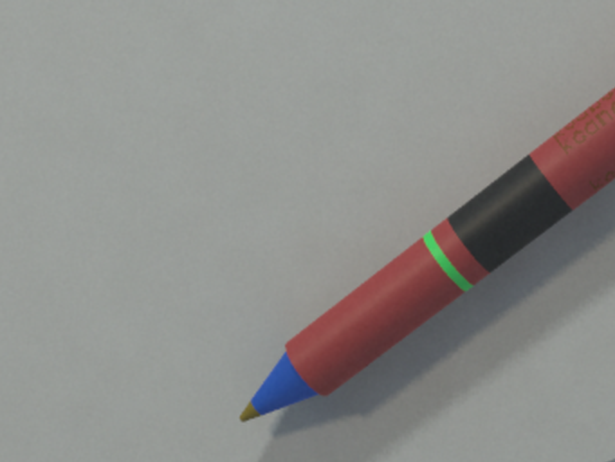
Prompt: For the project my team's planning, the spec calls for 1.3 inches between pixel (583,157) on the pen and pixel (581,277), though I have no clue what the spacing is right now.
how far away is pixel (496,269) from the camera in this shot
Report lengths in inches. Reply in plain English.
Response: Pixel (496,269) has a depth from the camera of 6.6 inches.

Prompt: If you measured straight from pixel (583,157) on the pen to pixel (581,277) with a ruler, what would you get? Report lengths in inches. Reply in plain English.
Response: The 3D distance between pixel (583,157) on the pen and pixel (581,277) comes to 0.7 inches.

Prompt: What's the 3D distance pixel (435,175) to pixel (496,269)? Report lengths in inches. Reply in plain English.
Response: From pixel (435,175) to pixel (496,269) it is 0.6 inches.

